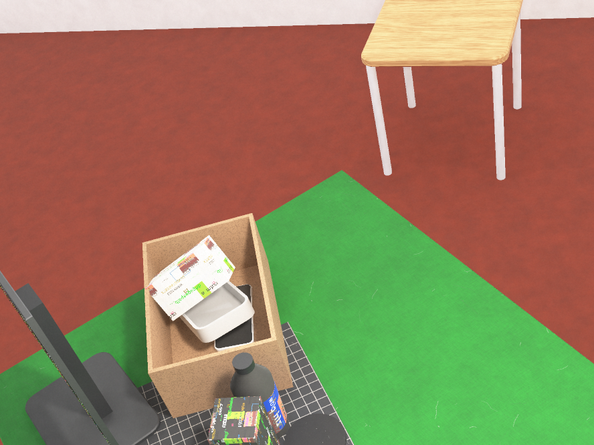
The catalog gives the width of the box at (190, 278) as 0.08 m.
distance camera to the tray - 1.48 m
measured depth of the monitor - 1.47 m
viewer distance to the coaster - 1.3 m
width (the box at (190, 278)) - 0.08 m
